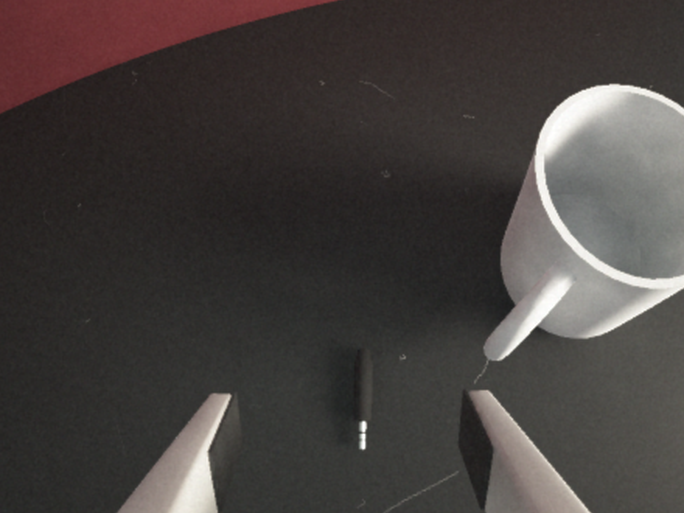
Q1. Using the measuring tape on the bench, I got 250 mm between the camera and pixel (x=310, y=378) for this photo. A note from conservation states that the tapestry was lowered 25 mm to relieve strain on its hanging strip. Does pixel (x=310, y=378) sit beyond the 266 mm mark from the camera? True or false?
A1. false

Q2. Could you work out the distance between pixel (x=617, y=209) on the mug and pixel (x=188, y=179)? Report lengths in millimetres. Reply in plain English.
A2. I get 245 mm.

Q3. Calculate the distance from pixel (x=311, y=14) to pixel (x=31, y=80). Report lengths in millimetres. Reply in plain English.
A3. Straight line: 228 mm.

